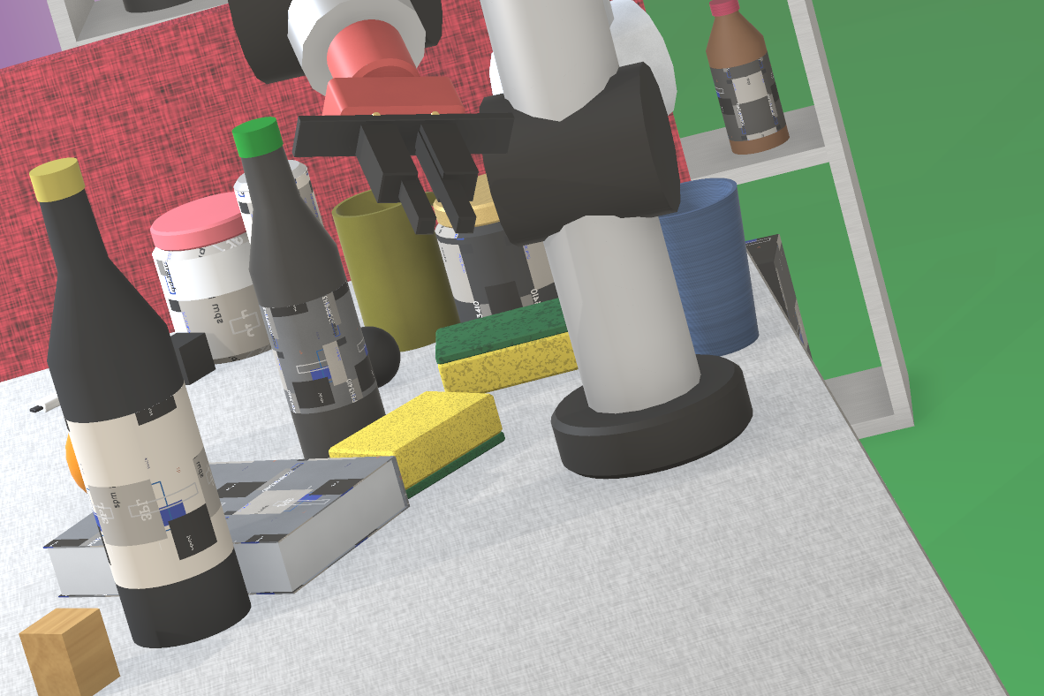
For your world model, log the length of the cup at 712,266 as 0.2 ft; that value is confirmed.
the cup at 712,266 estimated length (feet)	0.2
